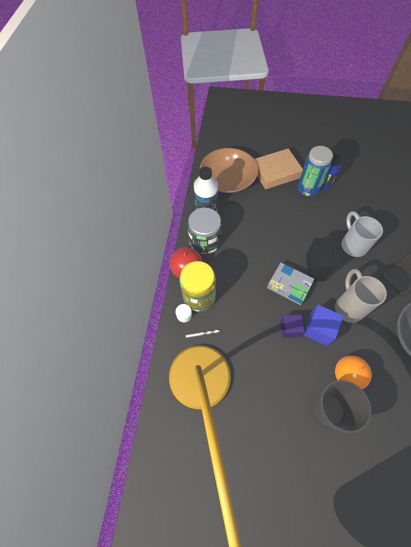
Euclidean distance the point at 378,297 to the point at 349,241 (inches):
6.7
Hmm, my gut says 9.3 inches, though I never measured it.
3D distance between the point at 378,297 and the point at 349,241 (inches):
6.7
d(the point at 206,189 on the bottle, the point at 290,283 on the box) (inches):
11.9
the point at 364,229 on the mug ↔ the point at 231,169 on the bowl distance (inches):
15.9
